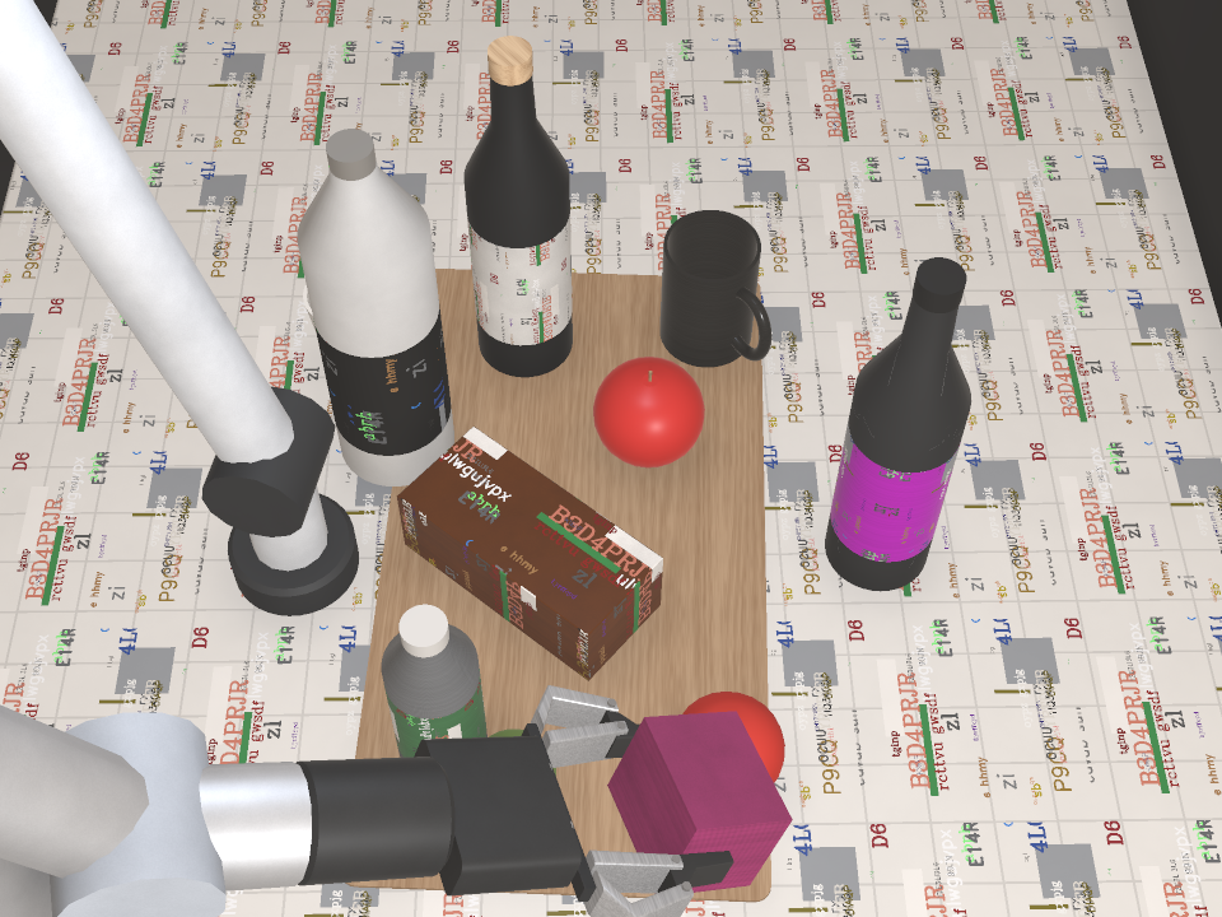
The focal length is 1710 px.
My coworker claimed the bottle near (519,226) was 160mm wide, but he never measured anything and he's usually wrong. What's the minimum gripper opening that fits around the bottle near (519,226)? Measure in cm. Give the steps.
Depth: about 122.8 cm
Opposite edges: (467, 210), (570, 202)
Size in the image = sqrt((570 - 467)^2 + (210 - 202)^2) = 103 px
True size = depth * size in the image / focal length = 122.8 * 103 / 1710 = 7.4 cm
